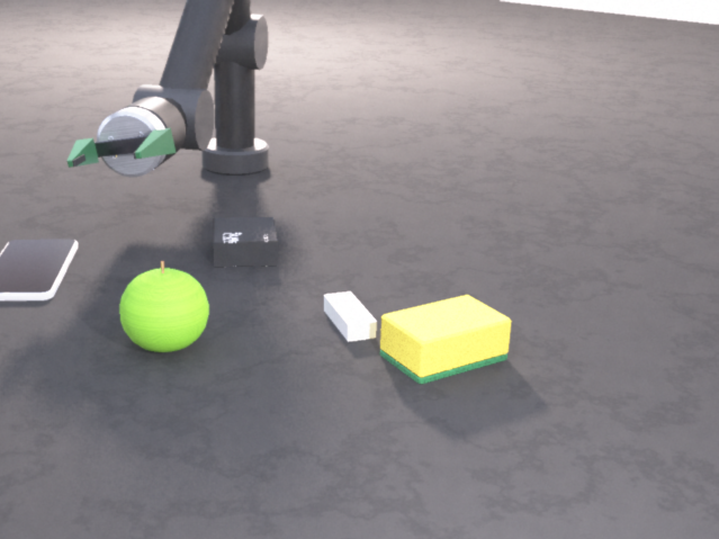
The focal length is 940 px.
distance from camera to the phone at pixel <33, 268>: 984 millimetres
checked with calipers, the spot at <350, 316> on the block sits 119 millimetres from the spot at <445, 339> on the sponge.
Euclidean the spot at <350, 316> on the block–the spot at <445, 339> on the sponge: 119 millimetres
